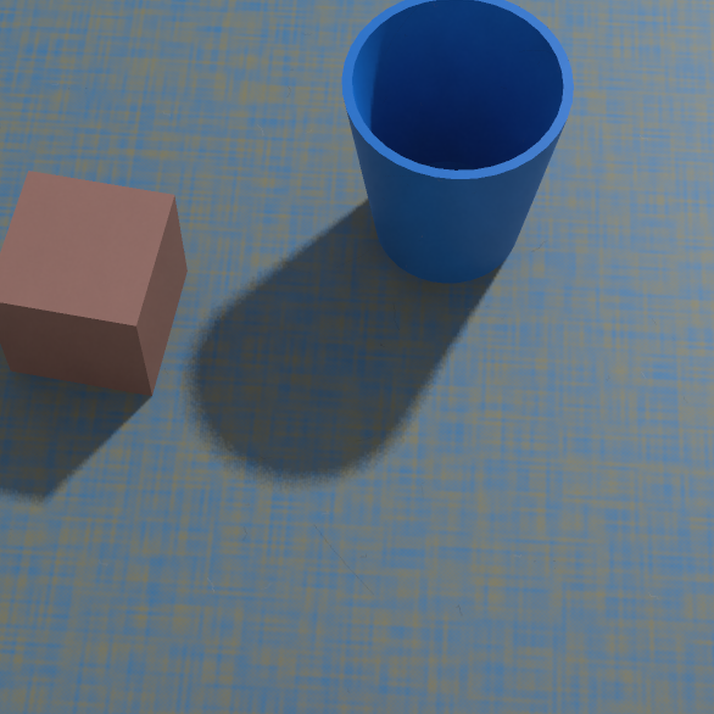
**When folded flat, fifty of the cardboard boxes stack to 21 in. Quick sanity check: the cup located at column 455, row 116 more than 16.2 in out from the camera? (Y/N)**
Y

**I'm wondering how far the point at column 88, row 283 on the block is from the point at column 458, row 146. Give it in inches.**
5.4 in

